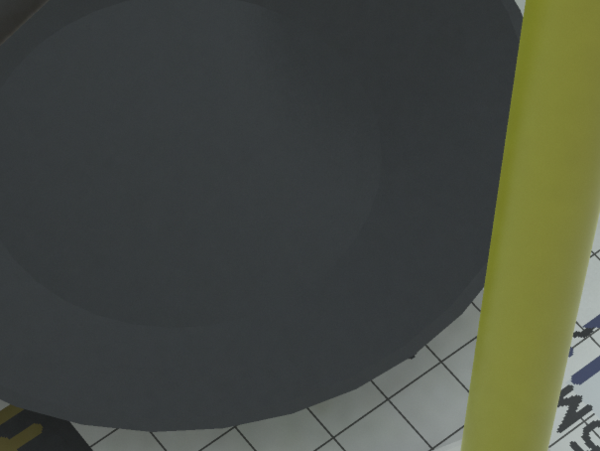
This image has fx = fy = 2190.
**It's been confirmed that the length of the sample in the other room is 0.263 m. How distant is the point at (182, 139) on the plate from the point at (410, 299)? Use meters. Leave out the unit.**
0.074

